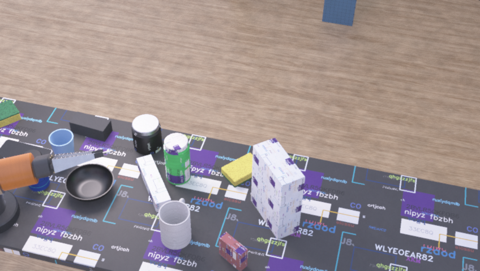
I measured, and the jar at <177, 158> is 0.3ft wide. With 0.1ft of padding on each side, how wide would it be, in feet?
0.5ft

